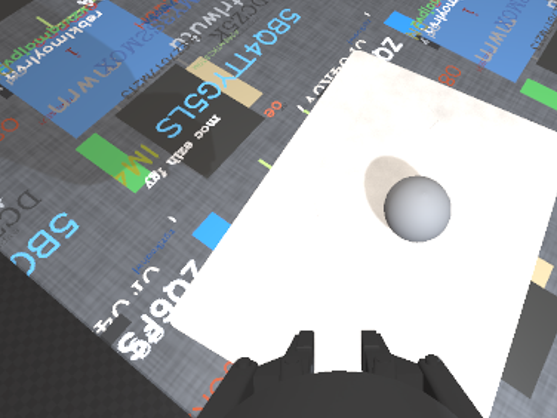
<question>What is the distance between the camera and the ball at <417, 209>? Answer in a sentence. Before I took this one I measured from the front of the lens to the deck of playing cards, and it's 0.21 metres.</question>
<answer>The depth is 0.32 metres.</answer>
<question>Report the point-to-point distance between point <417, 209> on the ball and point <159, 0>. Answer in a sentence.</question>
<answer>It's about 0.4 metres.</answer>
